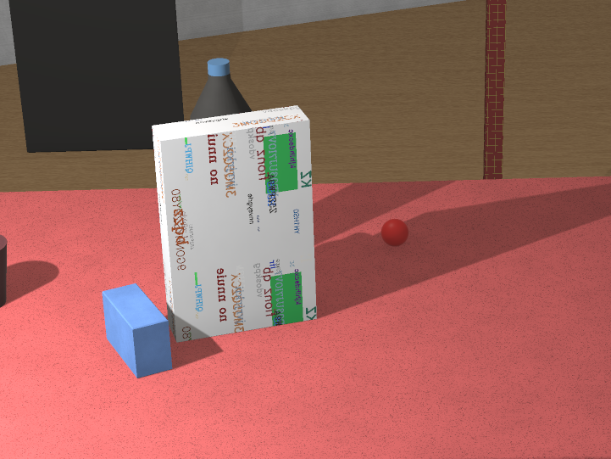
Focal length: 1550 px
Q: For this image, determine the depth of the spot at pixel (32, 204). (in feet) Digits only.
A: 8.1
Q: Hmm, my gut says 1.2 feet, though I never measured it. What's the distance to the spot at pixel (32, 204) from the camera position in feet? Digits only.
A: 8.1
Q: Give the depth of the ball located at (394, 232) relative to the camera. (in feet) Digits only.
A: 7.4
